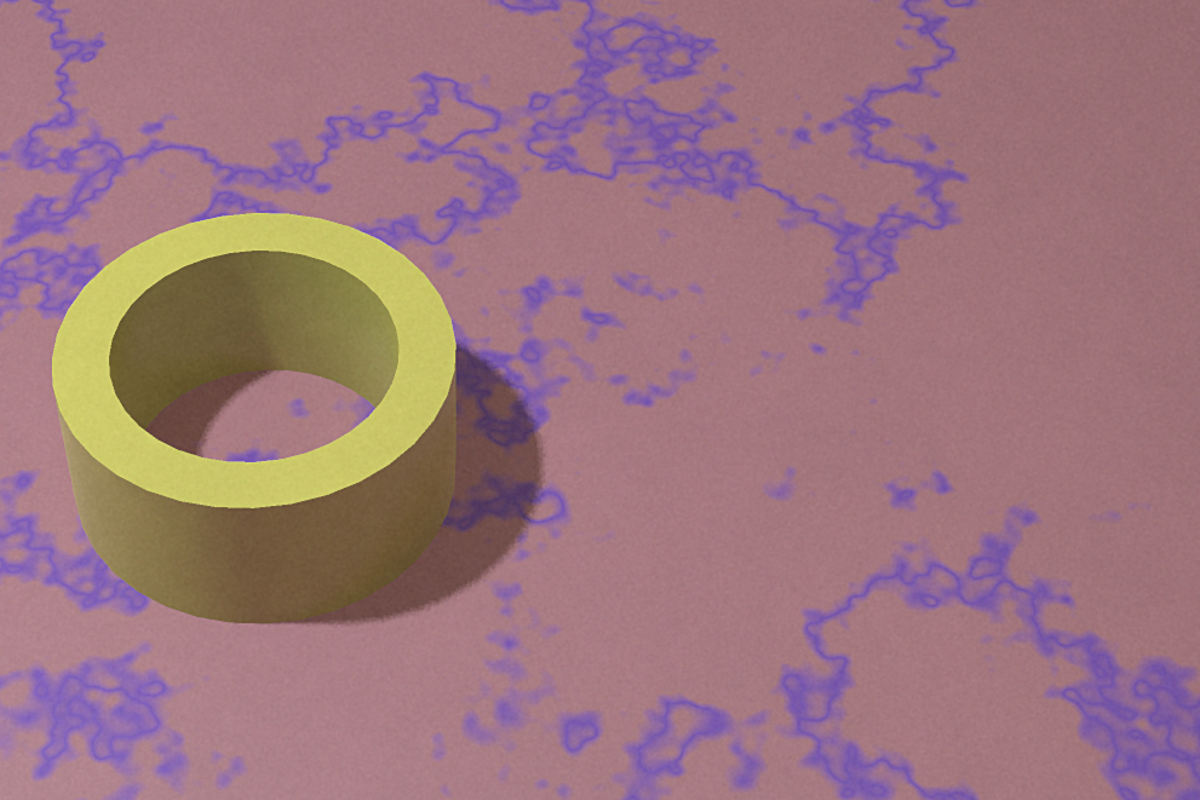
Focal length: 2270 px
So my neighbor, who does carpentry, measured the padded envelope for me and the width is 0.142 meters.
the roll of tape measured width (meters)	0.101
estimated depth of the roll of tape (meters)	0.641
